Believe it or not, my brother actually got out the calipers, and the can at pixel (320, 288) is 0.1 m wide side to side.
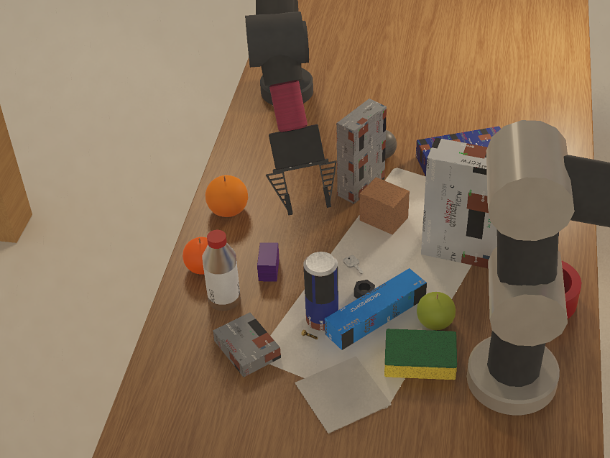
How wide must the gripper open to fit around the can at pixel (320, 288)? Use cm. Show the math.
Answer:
True size = 10.0 cm (your figure)
Answer: 10.0 cm
